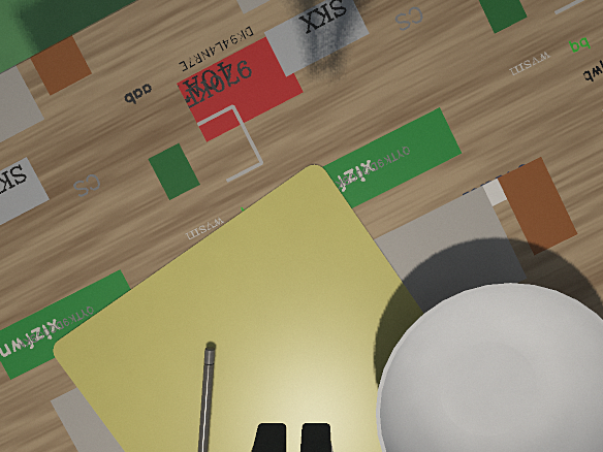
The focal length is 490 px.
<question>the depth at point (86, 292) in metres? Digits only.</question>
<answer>0.409</answer>
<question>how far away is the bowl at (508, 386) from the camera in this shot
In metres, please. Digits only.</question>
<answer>0.392</answer>
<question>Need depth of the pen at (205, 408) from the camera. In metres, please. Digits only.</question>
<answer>0.402</answer>
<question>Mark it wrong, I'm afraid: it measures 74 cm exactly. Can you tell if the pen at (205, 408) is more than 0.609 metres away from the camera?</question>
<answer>yes</answer>
